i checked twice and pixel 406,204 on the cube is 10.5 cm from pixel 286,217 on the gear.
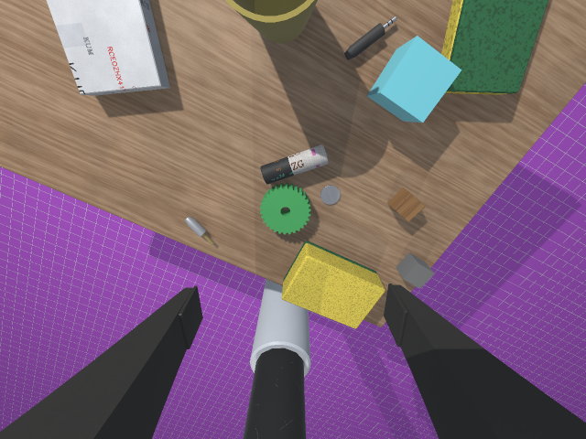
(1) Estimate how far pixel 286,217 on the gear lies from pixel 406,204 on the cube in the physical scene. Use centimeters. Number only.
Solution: 10.5
